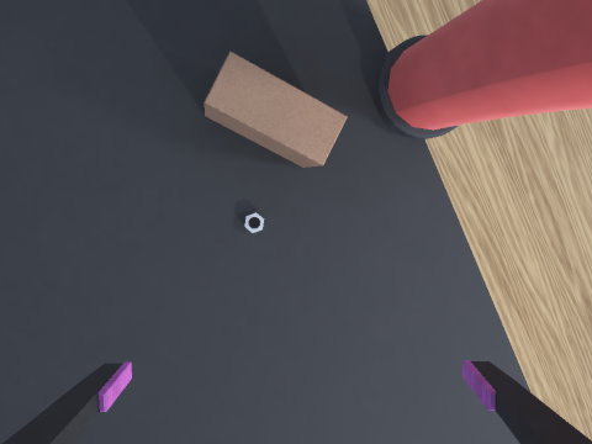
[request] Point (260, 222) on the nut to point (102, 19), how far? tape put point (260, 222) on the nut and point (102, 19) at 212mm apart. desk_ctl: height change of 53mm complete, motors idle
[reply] The stated value is 212mm.
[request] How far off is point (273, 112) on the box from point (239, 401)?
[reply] Straight line: 264mm.
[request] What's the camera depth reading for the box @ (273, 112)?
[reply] That's 356mm.
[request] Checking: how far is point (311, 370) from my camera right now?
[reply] 464mm from the camera.
